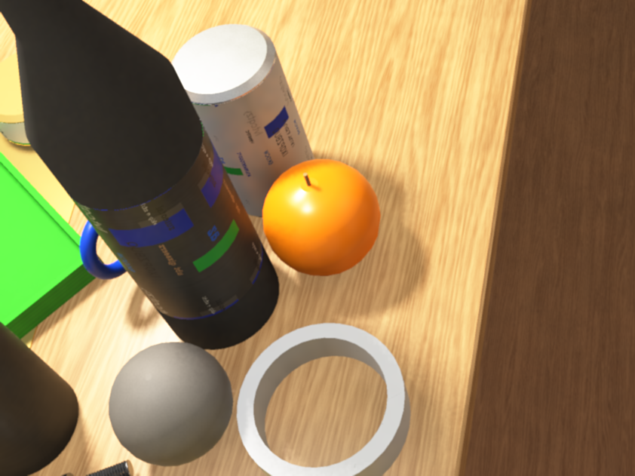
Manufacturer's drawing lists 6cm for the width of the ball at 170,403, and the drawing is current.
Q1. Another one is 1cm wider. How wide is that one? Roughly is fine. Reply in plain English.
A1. It works out to 7cm.

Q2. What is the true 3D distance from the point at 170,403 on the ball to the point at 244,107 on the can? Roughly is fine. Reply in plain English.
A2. A straight line from the point at 170,403 on the ball to the point at 244,107 on the can would be 16cm long.

